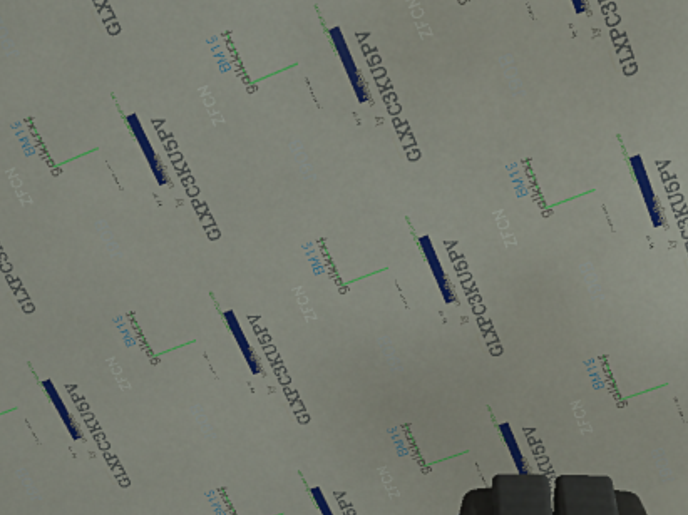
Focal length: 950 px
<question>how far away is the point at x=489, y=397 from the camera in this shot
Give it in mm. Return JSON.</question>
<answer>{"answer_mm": 226}</answer>
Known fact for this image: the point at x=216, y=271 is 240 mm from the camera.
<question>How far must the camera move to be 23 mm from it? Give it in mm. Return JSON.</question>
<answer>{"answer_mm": 217}</answer>
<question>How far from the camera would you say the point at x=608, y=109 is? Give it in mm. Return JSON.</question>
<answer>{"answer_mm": 214}</answer>
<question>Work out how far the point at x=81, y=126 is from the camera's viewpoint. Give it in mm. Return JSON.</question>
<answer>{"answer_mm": 234}</answer>
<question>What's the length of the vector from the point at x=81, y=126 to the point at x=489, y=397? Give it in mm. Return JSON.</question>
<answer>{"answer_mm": 120}</answer>
